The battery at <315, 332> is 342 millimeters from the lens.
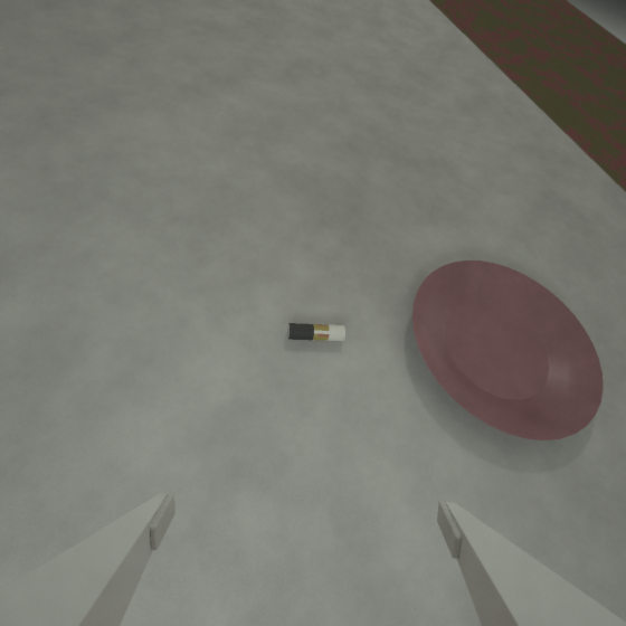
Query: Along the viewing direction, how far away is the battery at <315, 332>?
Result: That's 342 millimeters.
